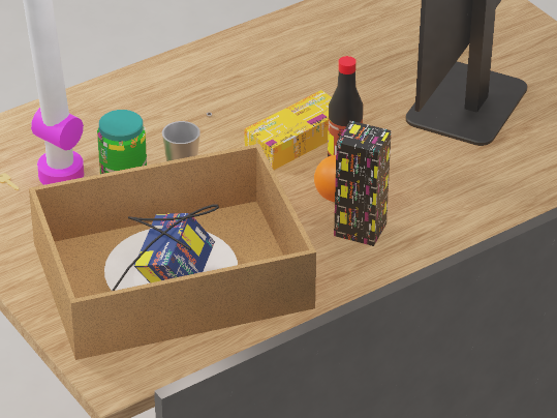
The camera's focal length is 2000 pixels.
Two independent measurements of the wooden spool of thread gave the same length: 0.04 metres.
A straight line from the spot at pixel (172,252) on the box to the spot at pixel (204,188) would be 0.25 metres long.
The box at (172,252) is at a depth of 3.2 metres.
